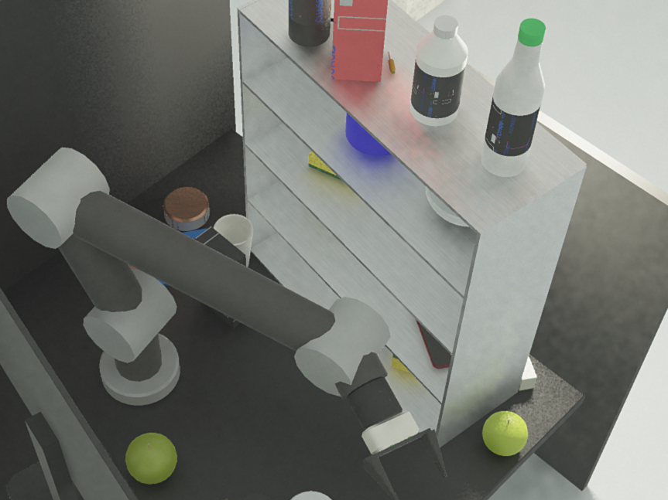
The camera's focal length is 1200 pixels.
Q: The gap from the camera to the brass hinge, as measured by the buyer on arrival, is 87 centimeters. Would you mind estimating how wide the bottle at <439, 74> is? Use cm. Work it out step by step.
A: Depth ≈ 154.6 cm
Edge pixels: (414, 67), (463, 73)
Span in the image = √((463 - 414)² + (73 - 67)²) = 49 px
True span = depth · span in the image / focal length = 154.6 · 49 / 1200 = 6.3 cm
